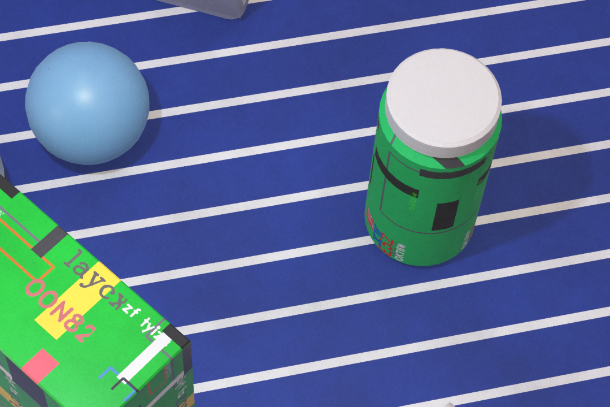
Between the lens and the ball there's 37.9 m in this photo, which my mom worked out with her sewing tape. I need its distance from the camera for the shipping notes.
Roughly 37.9 inches. The 37.9 m figure must have the wrong number or unit.
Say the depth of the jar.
Approximately 34.9 inches.
